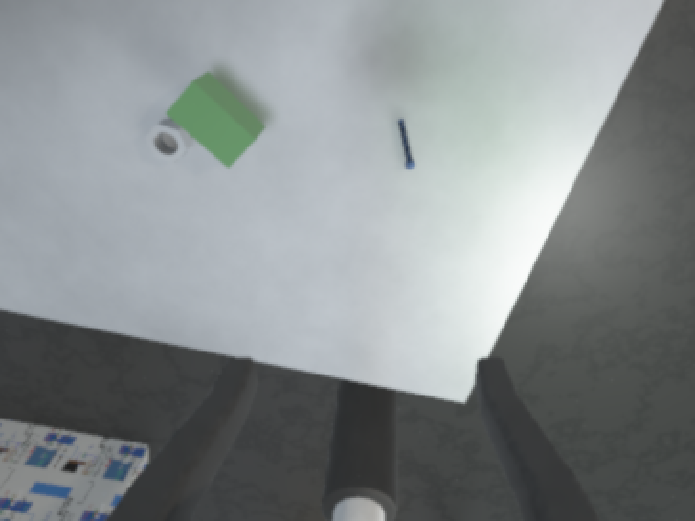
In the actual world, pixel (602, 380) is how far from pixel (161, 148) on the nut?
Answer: 148.8 cm
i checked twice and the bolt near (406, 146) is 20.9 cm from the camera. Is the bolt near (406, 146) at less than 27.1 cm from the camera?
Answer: yes
